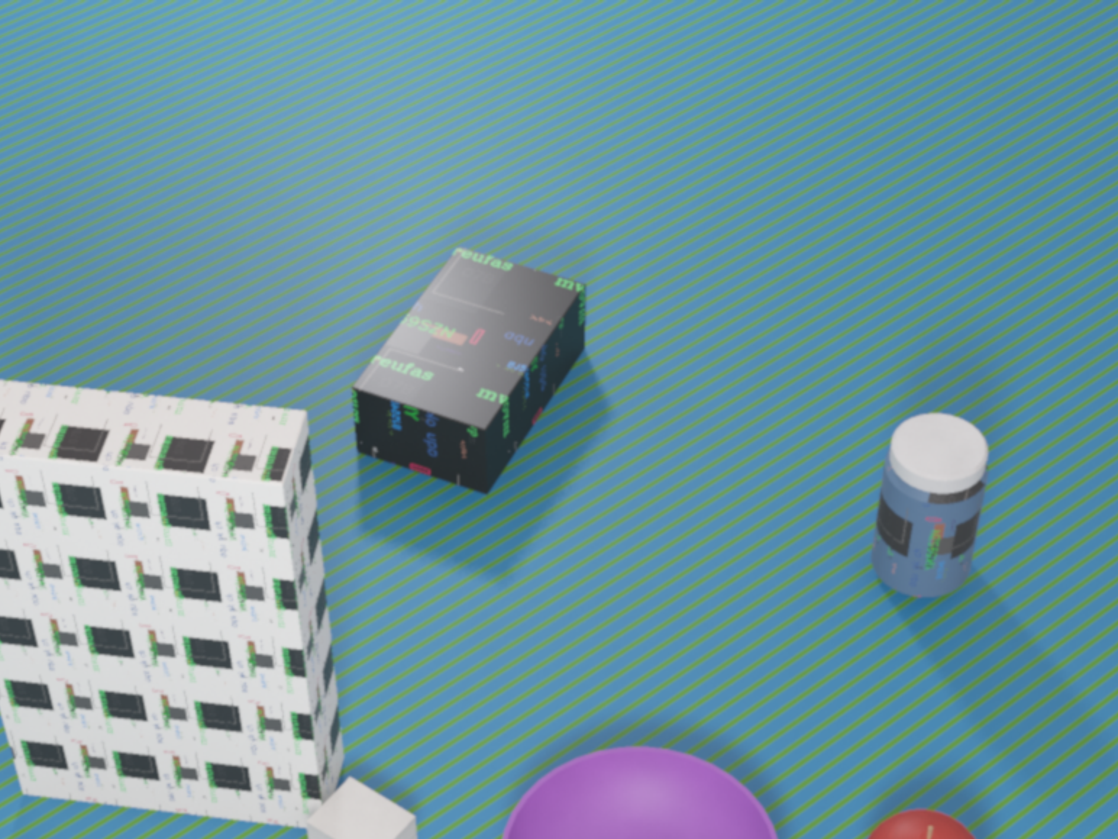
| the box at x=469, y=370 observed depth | 155 cm |
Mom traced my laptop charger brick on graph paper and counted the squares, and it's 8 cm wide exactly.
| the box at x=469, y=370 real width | 11 cm |
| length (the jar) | 12 cm |
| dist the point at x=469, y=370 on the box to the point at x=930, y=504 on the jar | 33 cm |
